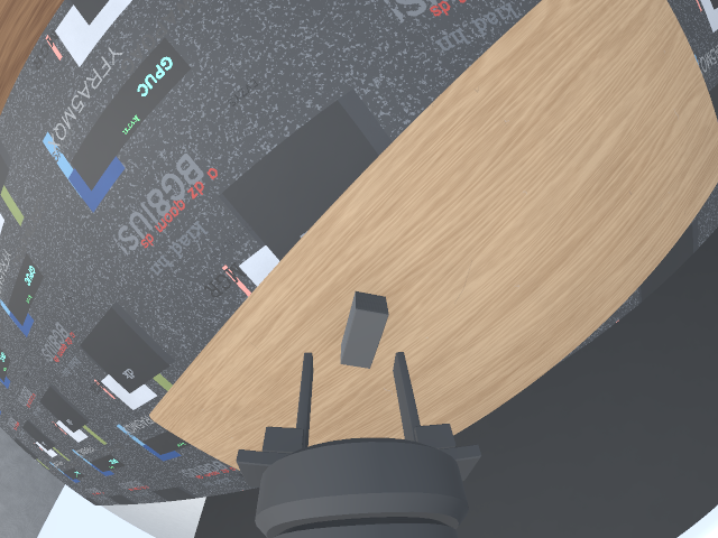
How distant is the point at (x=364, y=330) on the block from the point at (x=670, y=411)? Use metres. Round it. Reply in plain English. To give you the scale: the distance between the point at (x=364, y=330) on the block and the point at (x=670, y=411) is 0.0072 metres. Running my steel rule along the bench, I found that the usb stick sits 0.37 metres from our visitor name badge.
0.0072 metres can't be right. It looks like about 0.6 metres.

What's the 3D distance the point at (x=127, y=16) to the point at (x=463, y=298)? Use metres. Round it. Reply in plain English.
It's about 0.31 metres.

